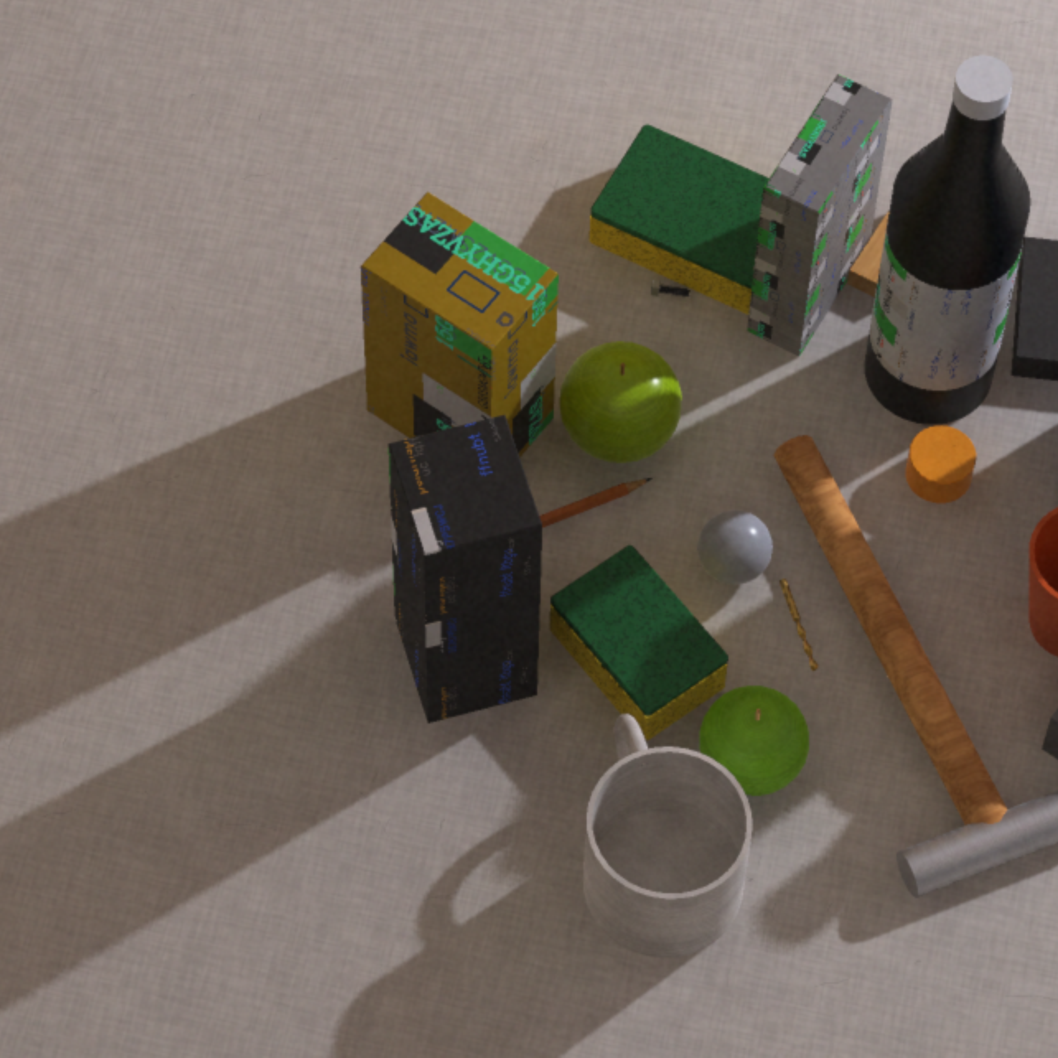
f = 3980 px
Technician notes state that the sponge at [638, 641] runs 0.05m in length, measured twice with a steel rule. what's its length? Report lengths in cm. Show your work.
Physical size ≈ 5.0 cm (your figure)
So the length is 5.0 cm.
